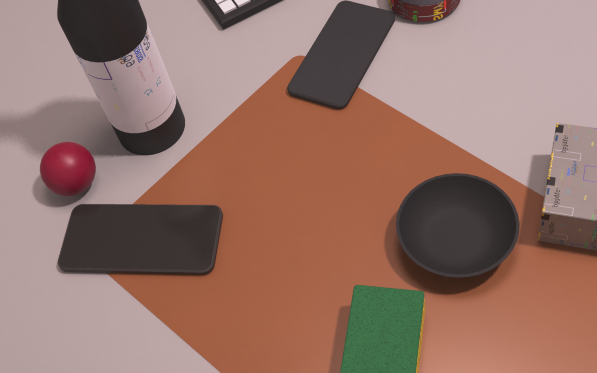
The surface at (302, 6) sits 40.9in from the camera.
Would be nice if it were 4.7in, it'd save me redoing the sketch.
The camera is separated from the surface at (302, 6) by 40.9in.
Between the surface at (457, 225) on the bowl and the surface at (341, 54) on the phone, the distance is 9.9in.
